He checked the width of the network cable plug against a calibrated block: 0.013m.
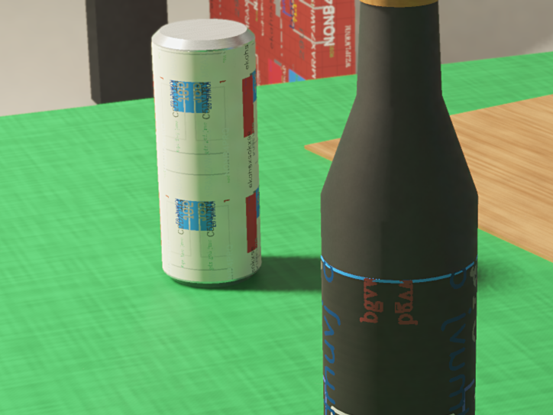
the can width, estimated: 0.052m.
